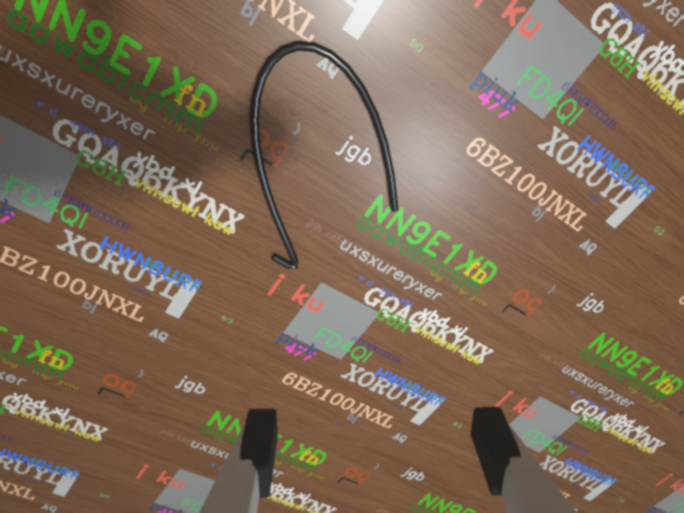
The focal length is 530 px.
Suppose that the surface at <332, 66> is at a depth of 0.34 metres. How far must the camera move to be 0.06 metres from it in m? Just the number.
0.28
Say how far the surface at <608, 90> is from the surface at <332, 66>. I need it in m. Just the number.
0.193
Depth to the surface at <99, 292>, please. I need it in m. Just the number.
0.408
